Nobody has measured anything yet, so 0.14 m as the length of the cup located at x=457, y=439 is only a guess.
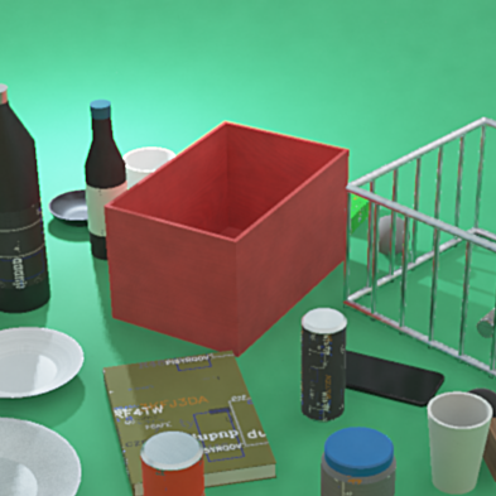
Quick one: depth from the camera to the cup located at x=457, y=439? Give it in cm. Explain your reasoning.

Actual span ≈ 11.3 cm
Opposite edges: (460, 393), (460, 494)
Span in the image = 494 - 393 = 101 px
Focal length ≈ 1490 px
Distance = focal length × actual span / span in the image = 1490 × 11.3 / 101 = 166.7 cm
